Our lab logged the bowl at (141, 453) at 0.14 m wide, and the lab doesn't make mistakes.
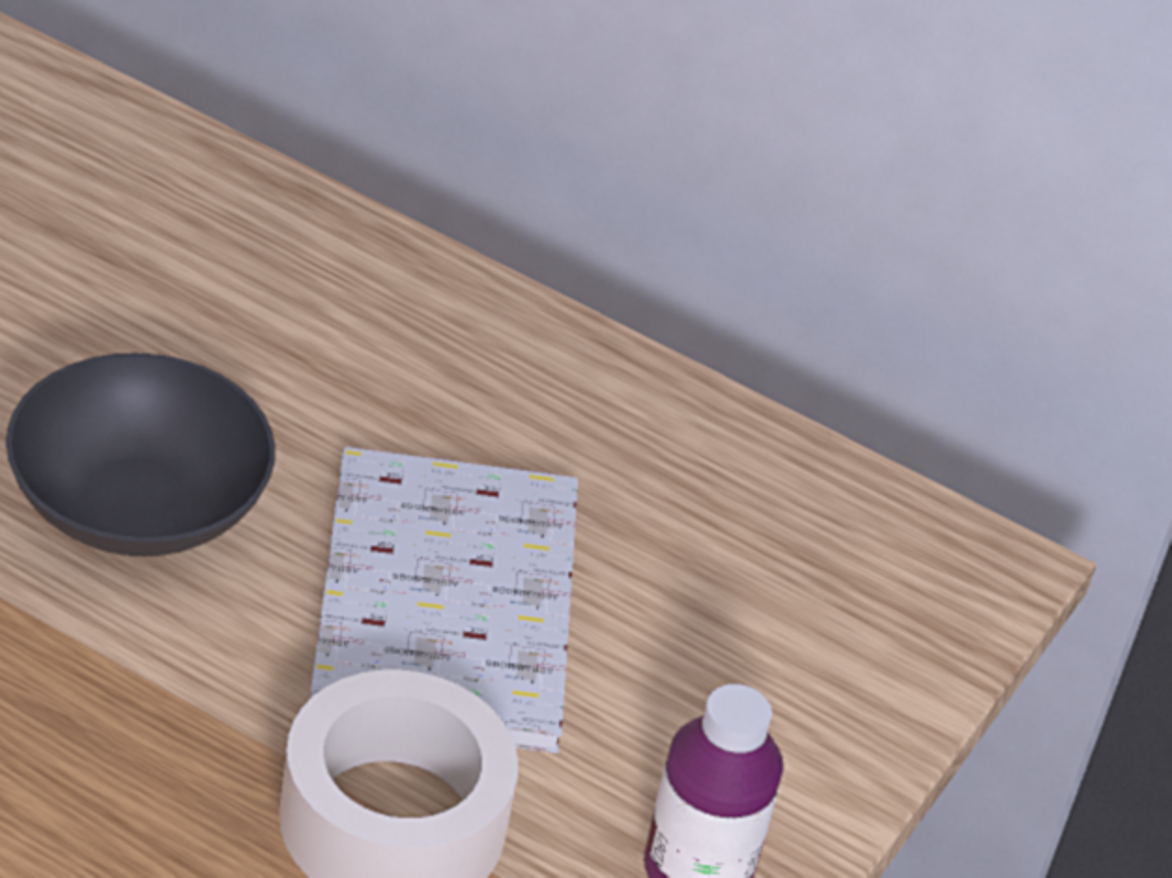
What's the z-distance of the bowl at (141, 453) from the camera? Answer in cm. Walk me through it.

Real size ≈ 14.0 cm (as stated)
Opposite edges: (8, 454), (273, 454)
Size in the image = 273 - 8 = 265 px
Focal length ≈ 3440 px
Depth = focal length * real size / size in the image = 3440 * 14.0 / 265 = 181.7 cm
